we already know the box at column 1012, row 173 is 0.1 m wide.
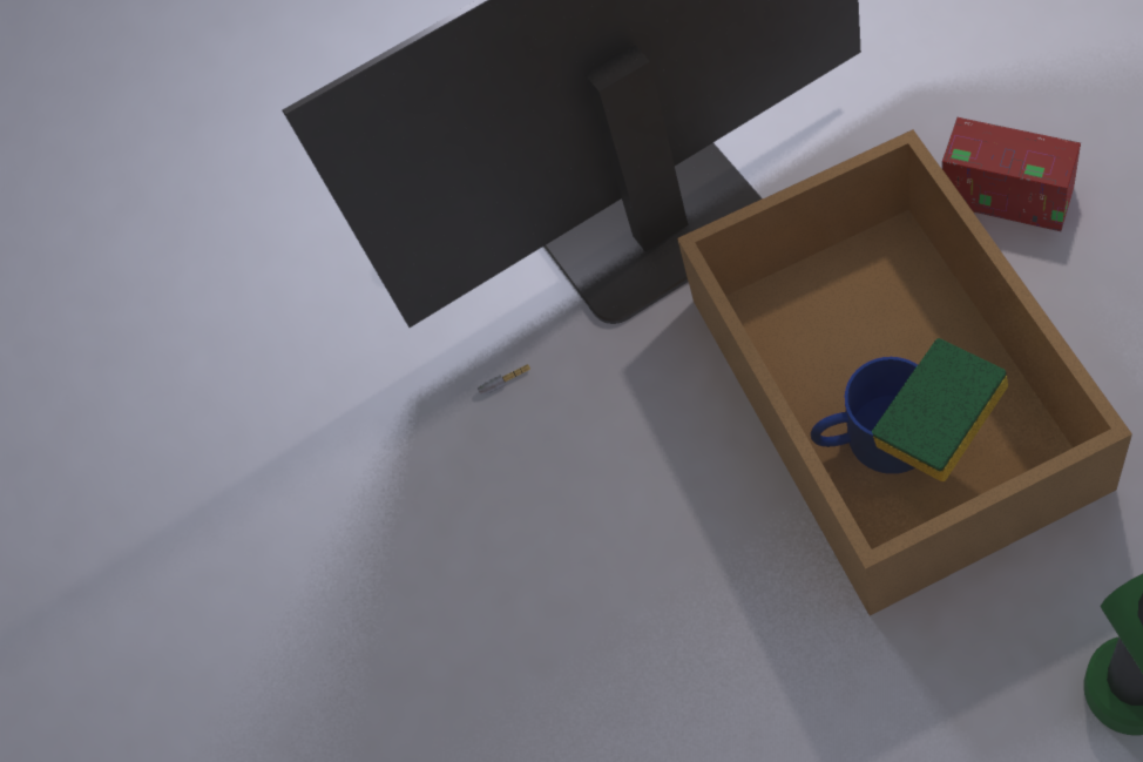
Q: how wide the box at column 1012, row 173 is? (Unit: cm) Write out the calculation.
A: True span = 10.0 cm (from the question)
There's nothing to calculate: the width is 10.0 cm.
